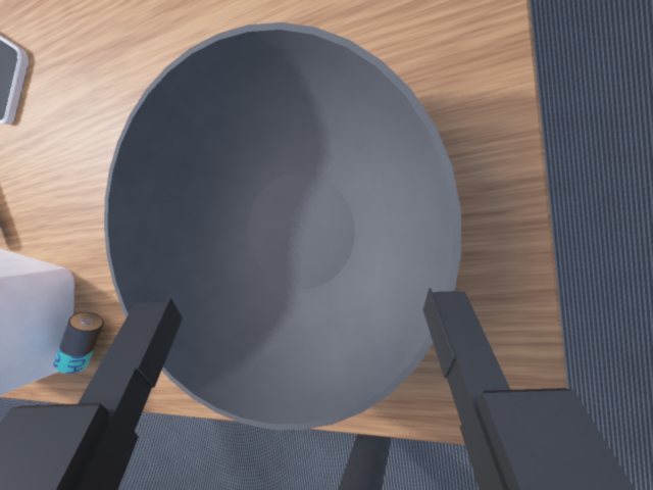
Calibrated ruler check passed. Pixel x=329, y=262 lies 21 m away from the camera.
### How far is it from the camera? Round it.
Roughly 21 cm. The 21 m figure must have the wrong number or unit.

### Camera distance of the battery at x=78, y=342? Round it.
roughly 27 cm

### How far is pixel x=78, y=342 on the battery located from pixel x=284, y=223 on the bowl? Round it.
roughly 22 cm

